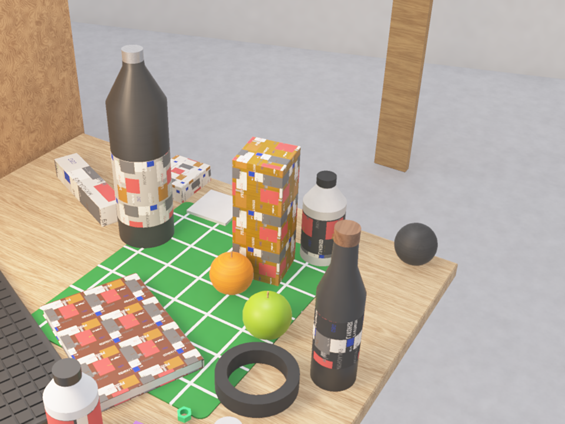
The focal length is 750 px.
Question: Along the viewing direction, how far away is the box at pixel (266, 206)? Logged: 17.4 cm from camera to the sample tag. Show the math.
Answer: Real size: about 21.2 cm
Edges: (259, 281), (267, 139)
Size in pixels = sqrt((267 - 259)^2 + (281 - 139)^2) = 142 px
Depth = focal length * real size / size in pixels = 750 * 21.2 / 142 = 112.0 cm
